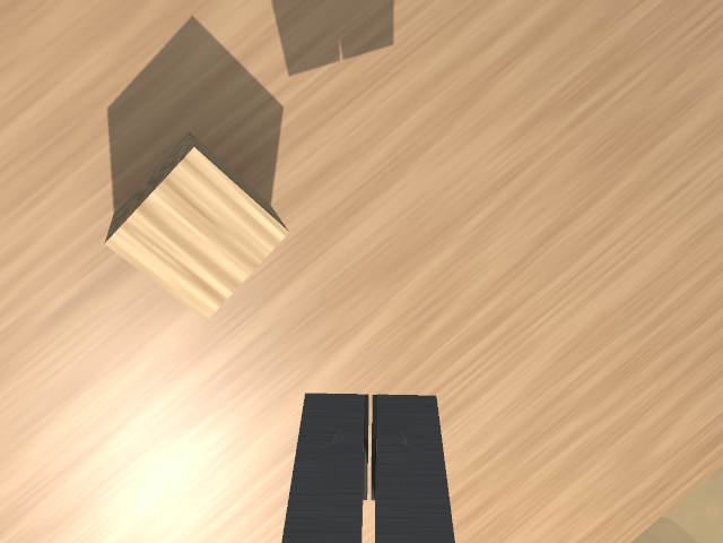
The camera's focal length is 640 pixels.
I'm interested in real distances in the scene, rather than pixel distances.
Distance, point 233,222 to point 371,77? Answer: 3 in
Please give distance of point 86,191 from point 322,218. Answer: 3.2 in
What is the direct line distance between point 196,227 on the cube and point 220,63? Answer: 2.3 in
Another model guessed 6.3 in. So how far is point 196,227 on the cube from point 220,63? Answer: 2.3 in
